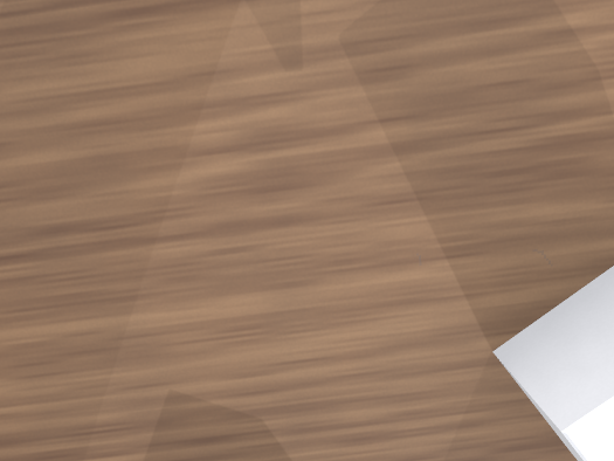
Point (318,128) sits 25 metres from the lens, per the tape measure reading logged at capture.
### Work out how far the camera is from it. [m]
That 25 metres doesn't fit this picture. I'd estimate 0.16 metres.

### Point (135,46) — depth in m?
0.152 metres.

